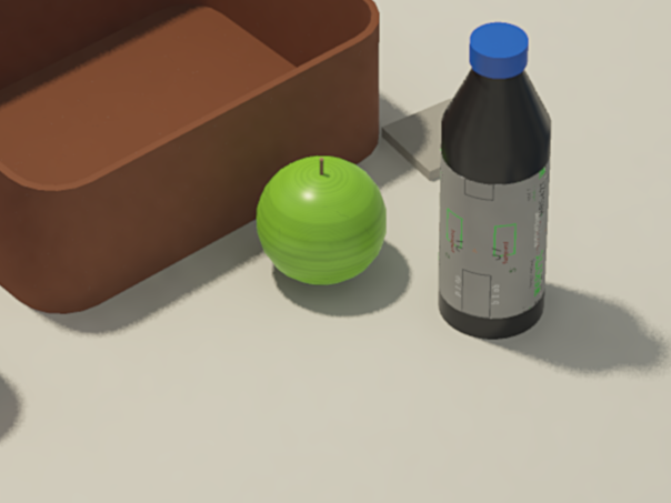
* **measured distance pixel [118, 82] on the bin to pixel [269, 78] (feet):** 0.3
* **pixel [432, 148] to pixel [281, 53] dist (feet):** 0.4
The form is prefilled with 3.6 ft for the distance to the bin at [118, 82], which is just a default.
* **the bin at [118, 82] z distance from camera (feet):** 7.1
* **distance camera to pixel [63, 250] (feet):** 6.6
